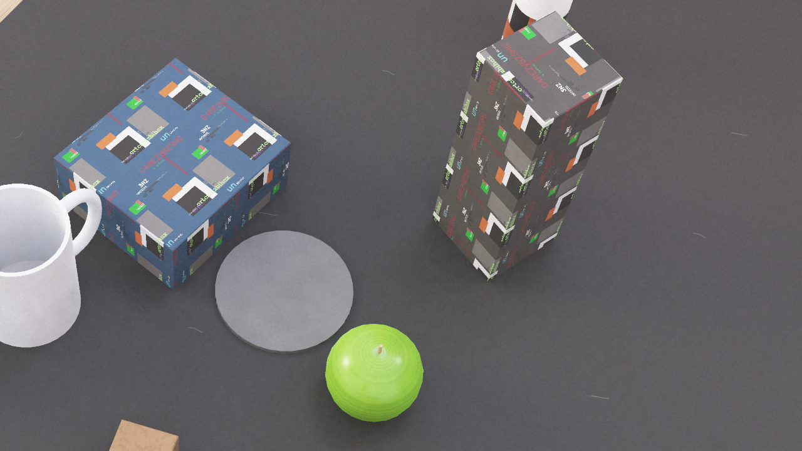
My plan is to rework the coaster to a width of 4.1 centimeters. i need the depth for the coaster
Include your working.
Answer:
Real size: about 10.4 cm
Edges: (215, 291), (353, 291)
Apparent size = 353 - 215 = 138 px
Focal length: about 1380 px
Distance = focal length * real size / apparent size = 1380 * 10.4 / 138 = 104.0 cm
